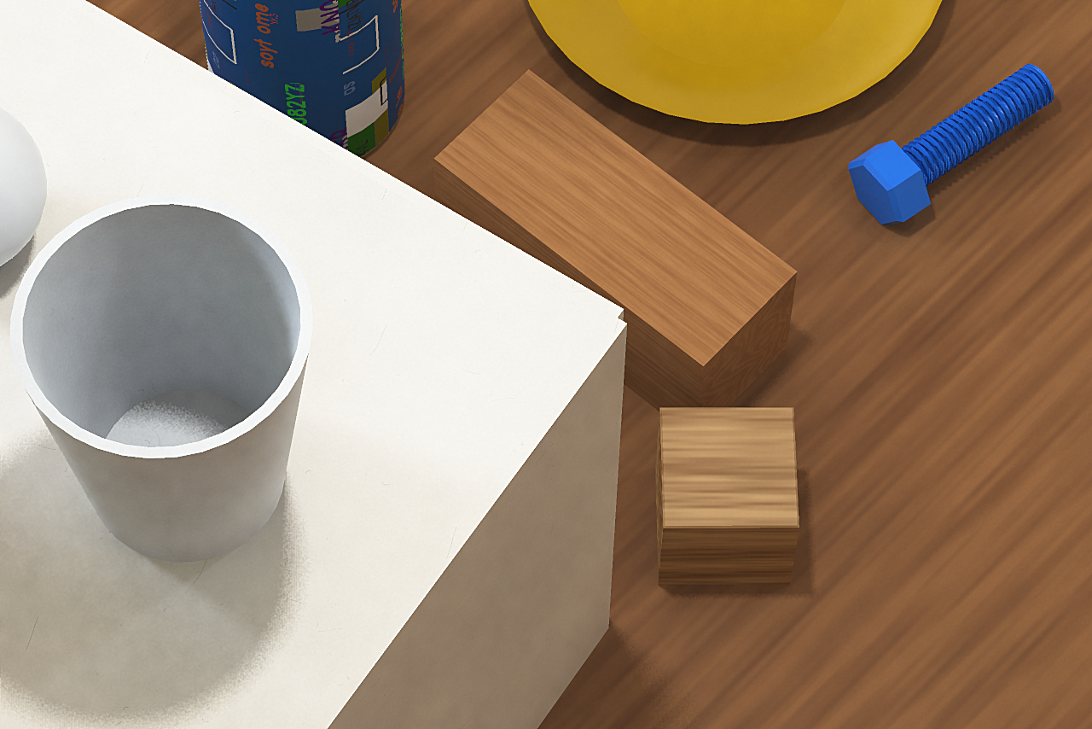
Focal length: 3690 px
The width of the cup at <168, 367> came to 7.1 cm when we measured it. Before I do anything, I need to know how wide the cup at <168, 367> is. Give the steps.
Physical size ~ 7.1 cm (your figure)
There's nothing to calculate: the width is 7.1 cm.
